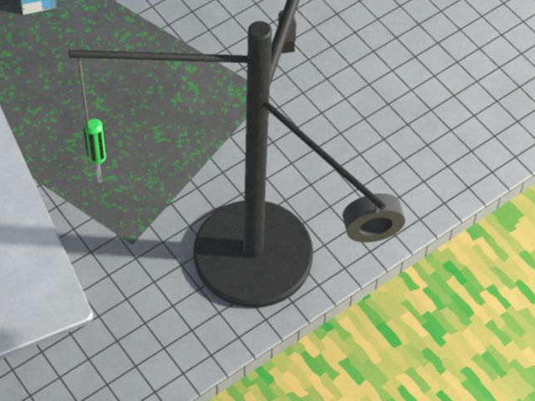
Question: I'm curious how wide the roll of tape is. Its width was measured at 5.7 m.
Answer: 5.7 m can't be right. It looks like about 0.05 m.

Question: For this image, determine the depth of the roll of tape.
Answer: Roughly 1.43 m from the viewpoint.

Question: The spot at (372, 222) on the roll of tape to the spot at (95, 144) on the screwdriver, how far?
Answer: Looks like 0.28 m.

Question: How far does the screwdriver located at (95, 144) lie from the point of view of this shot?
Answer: 1.47 m.

